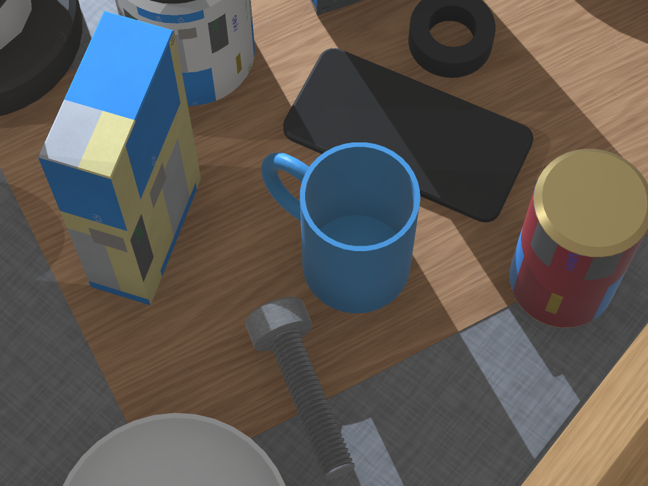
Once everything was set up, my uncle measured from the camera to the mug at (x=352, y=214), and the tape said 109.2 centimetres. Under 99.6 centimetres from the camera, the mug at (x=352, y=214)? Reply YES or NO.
NO
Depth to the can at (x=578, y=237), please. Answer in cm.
In camera coordinates, the can at (x=578, y=237) has a depth of 93.3 centimetres.
